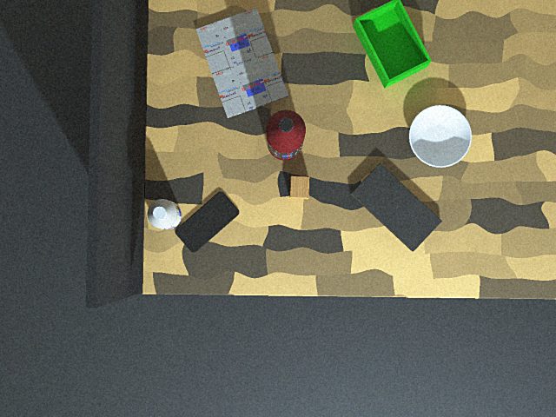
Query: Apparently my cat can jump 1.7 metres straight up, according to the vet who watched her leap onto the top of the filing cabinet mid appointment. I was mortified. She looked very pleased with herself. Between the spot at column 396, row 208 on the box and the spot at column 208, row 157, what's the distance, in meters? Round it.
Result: 0.5 metres
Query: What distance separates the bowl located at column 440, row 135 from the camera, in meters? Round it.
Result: 2.1 metres
